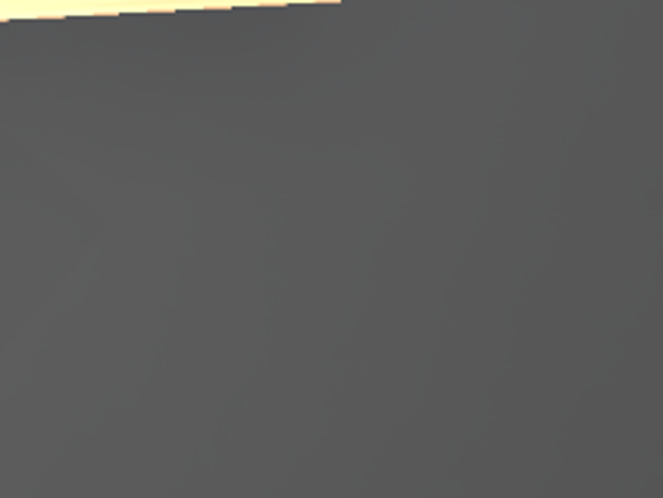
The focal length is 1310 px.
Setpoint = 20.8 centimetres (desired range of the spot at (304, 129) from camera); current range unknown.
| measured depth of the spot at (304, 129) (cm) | 25.9 |
